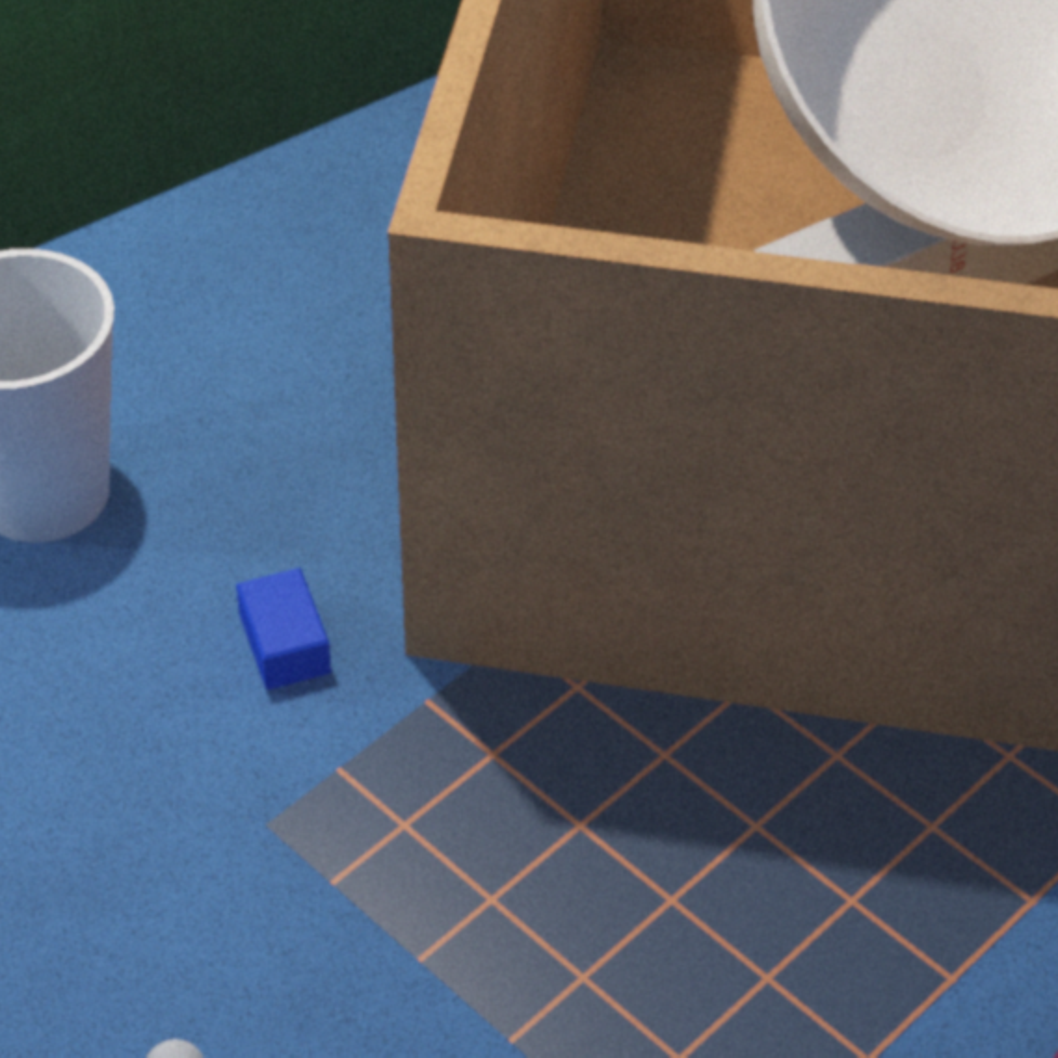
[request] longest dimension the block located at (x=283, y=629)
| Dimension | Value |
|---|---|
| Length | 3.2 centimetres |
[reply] 3.2 centimetres
